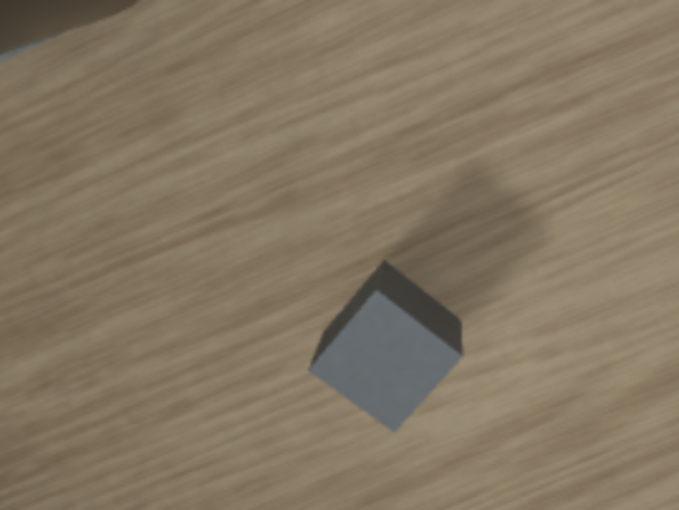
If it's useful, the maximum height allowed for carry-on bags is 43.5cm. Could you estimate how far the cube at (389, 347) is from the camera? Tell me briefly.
The camera sees the cube at (389, 347) at a depth of 19.6cm.
